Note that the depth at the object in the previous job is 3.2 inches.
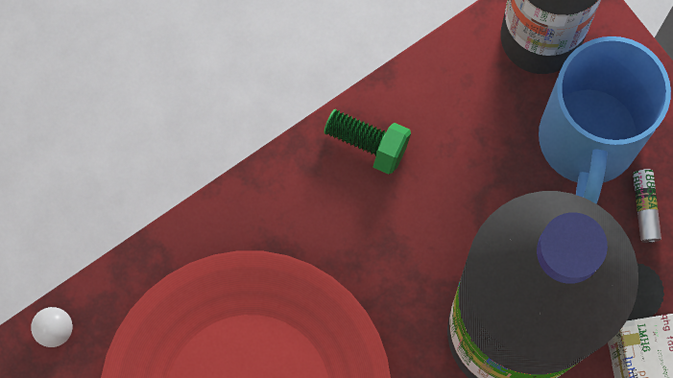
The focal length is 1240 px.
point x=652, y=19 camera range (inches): 63.8
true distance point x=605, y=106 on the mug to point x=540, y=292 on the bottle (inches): 13.3
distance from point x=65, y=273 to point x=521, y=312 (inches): 42.1
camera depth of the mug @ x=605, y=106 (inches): 34.8
